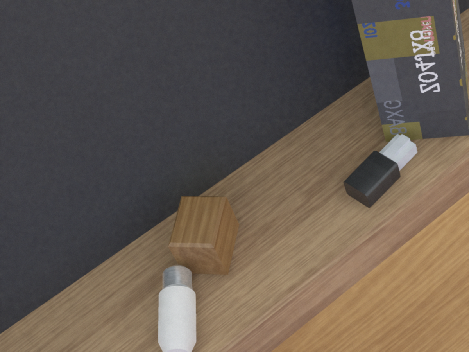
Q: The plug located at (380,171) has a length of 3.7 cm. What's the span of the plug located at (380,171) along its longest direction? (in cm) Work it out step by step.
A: Physical size ≈ 3.7 cm (given)
So the length is 3.7 cm.
